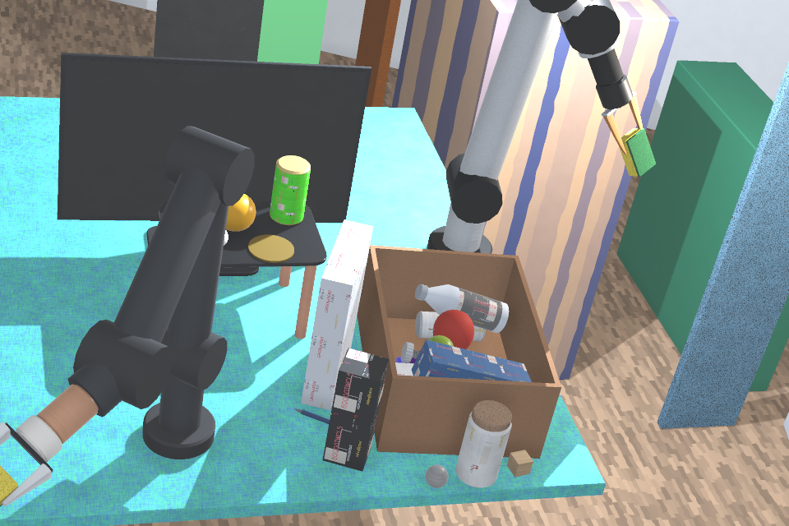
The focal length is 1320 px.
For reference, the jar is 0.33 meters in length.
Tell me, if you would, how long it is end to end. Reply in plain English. It's 0.33 meters long.
